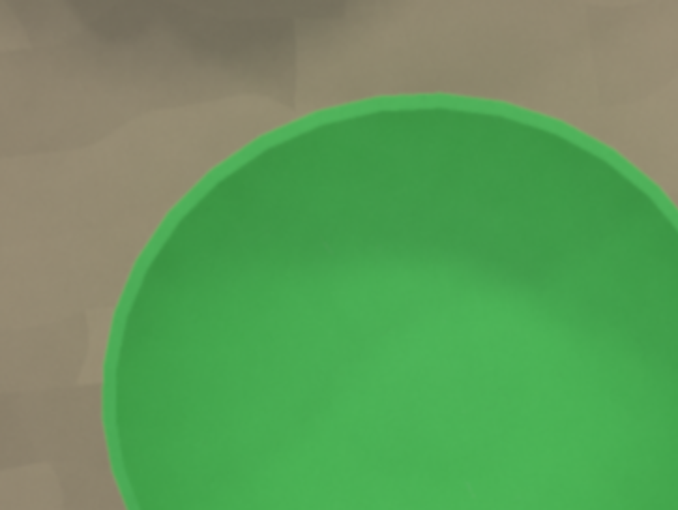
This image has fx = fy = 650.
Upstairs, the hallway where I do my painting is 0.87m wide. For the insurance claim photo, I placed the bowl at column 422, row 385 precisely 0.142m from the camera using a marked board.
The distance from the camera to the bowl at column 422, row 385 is 0.142m.
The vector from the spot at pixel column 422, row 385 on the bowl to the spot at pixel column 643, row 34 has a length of 0.086m.
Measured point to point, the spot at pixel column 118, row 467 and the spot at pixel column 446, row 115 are 0.085m apart.
